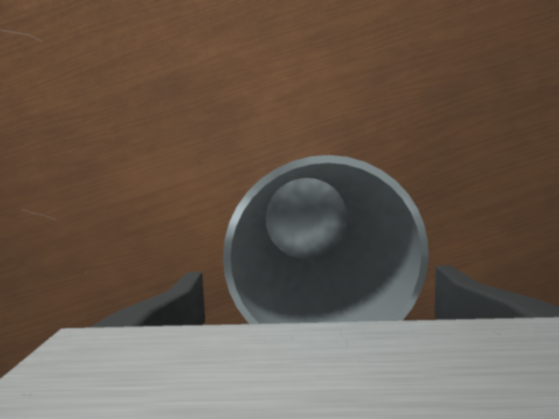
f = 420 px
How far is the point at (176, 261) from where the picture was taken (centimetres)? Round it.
28 centimeters
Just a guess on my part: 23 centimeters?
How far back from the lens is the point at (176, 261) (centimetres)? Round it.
28 centimeters
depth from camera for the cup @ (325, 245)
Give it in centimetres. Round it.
27 centimeters
